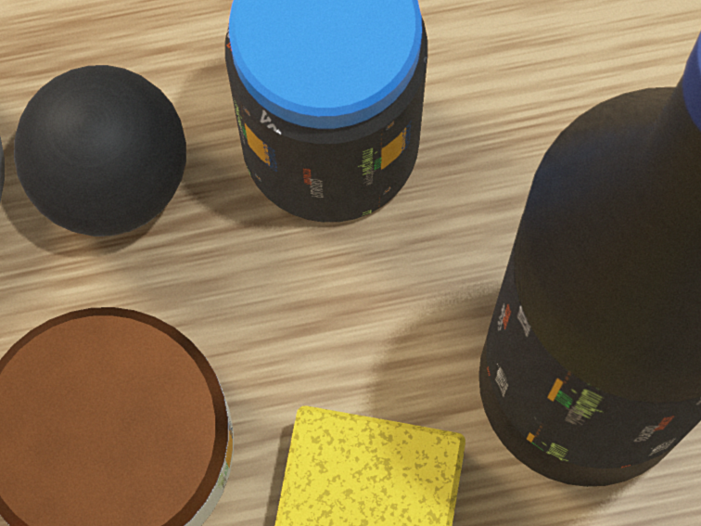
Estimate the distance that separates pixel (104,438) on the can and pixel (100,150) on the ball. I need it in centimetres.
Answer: 9.5 centimeters
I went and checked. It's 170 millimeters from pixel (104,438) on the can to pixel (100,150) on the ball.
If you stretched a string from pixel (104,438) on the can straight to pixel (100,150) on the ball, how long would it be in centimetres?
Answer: 17 centimeters
